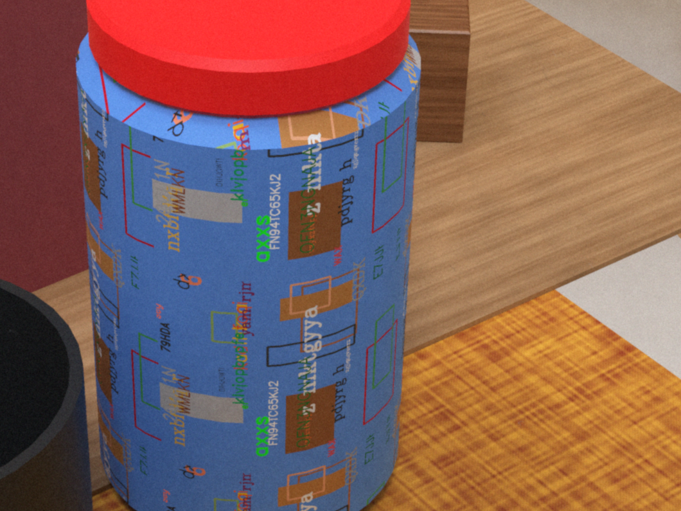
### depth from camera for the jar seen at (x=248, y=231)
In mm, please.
427 mm

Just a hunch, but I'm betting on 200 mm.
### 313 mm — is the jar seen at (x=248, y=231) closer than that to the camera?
no

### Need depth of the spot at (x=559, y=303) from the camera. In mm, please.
589 mm

